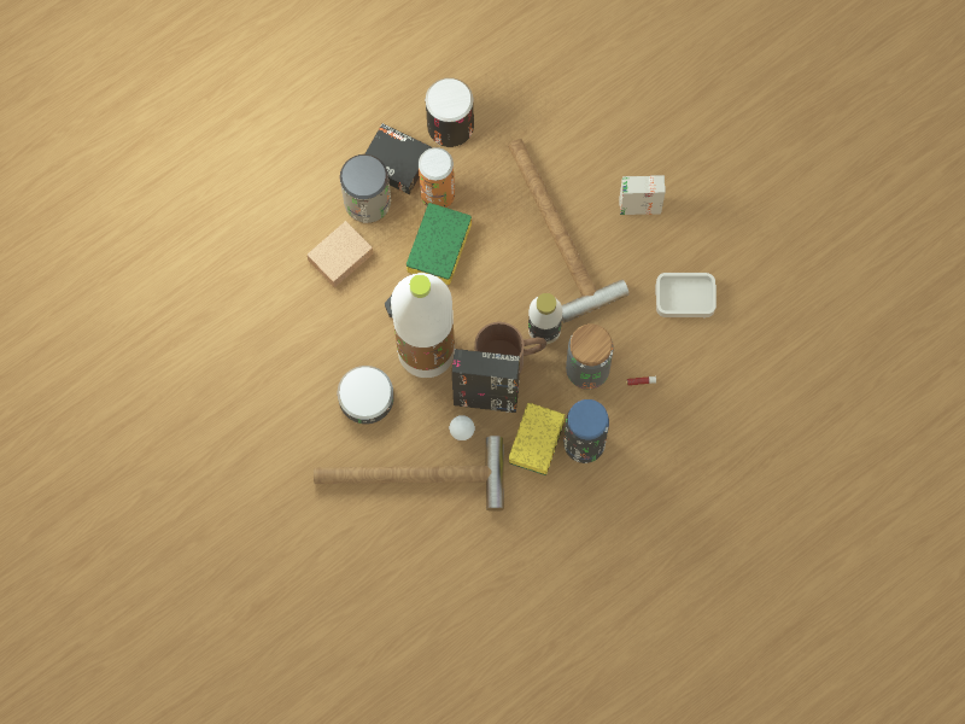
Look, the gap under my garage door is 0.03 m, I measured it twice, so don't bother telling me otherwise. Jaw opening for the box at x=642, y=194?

~0.07 m.

